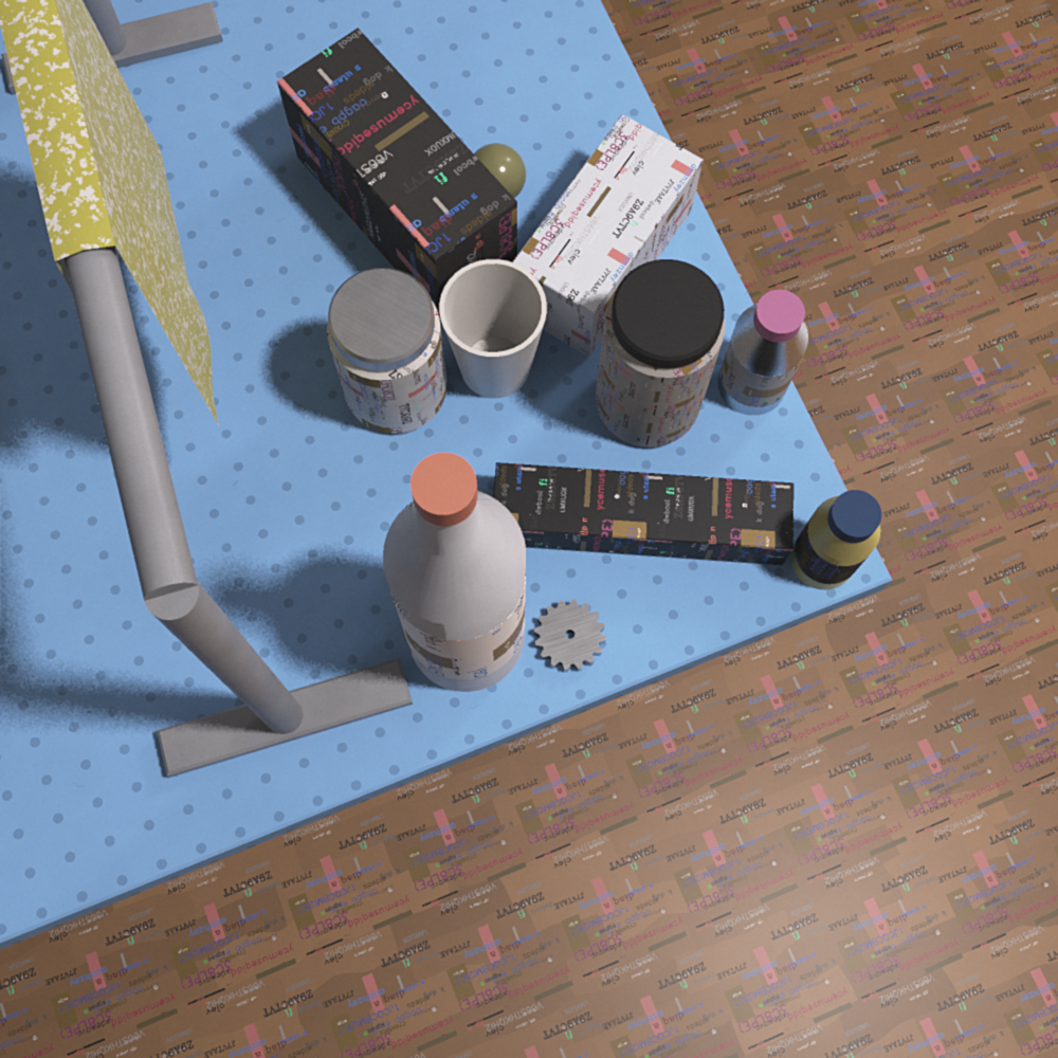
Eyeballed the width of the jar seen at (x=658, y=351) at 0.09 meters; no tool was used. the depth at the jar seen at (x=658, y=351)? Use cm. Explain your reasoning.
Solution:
Physical size ≈ 6.9 cm
Edge pixels: (603, 339), (713, 366)
Apparent size = sqrt((713 - 603)^2 + (366 - 339)^2) = 113 px
Focal length ≈ 1400 px
Distance from the camera = focal length * physical size / apparent size = 1400 * 6.9 / 113 = 85.5 cm
